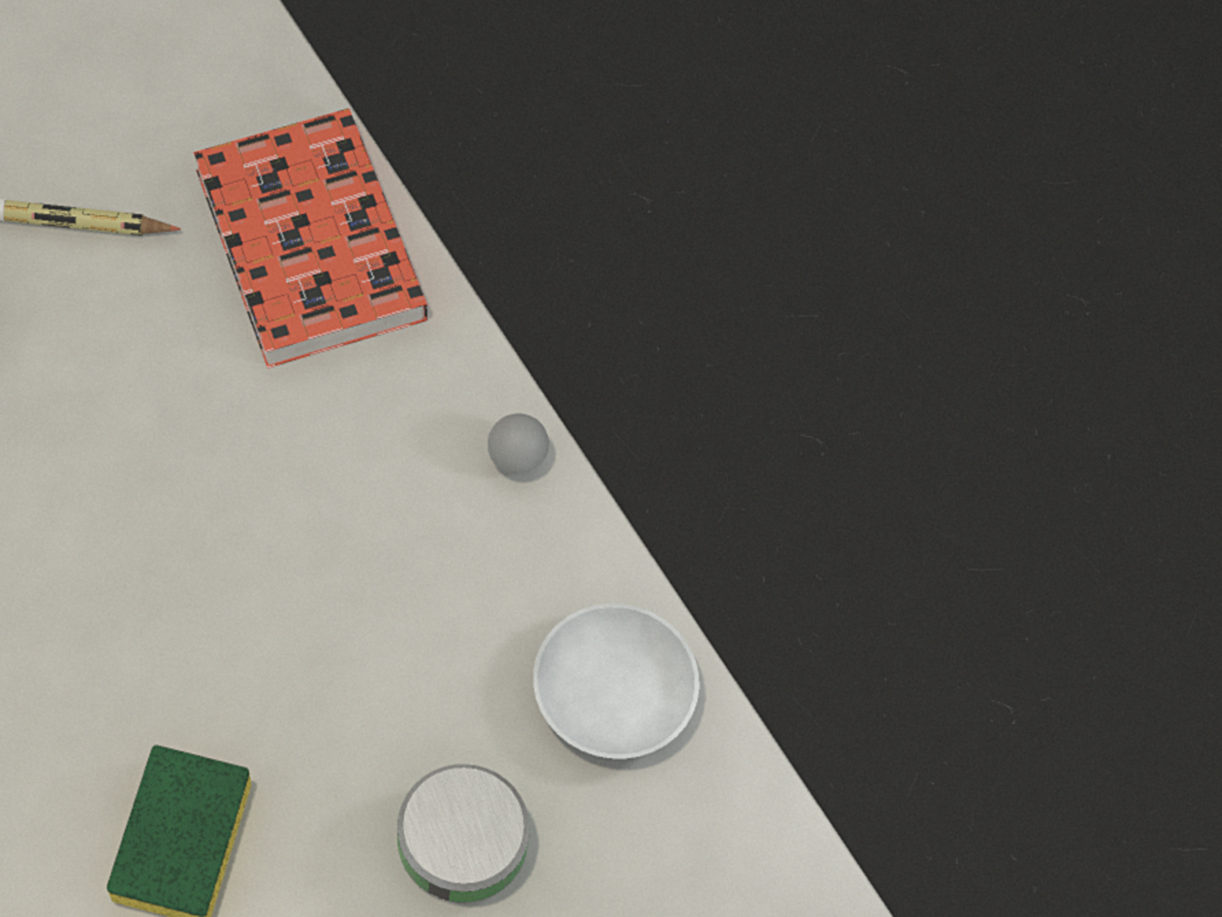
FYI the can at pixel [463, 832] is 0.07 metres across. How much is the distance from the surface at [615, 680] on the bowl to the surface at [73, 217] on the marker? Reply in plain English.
I get 0.44 metres.

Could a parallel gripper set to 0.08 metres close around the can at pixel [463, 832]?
yep

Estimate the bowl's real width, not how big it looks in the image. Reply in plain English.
0.09 metres wide.

